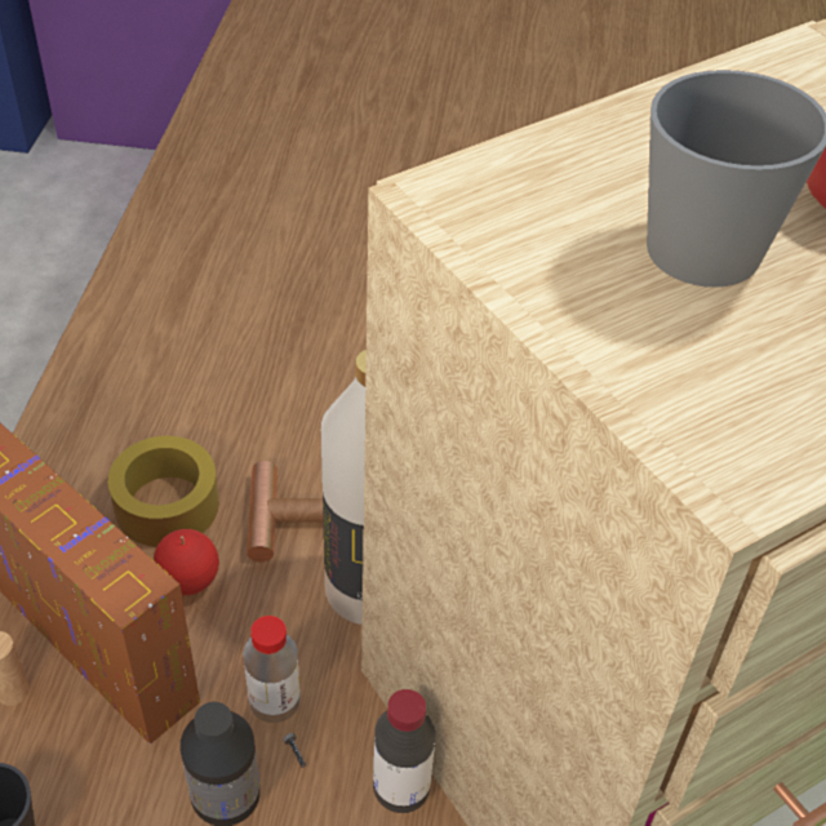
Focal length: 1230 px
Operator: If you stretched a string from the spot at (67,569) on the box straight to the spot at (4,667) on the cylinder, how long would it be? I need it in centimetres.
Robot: 14.8
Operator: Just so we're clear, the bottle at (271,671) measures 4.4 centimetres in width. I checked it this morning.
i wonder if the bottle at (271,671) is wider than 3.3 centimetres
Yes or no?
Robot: Yes.
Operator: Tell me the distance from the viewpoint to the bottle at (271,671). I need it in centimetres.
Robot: 104.2
